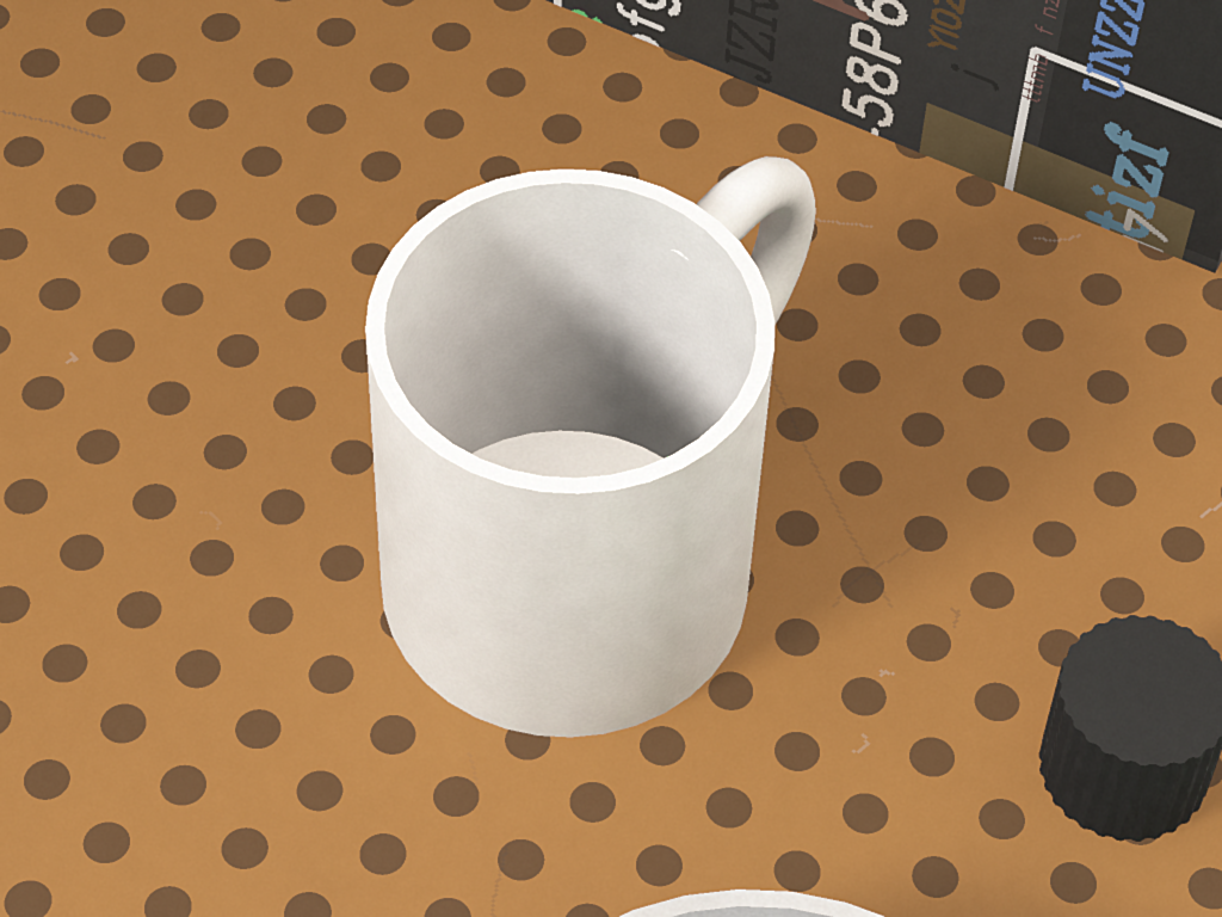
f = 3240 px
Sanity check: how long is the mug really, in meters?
0.101 m end to end.
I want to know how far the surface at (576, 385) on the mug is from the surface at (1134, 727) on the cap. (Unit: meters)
The distance is about 0.123 m.
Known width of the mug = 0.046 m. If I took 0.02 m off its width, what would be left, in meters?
That would be 0.026 m.
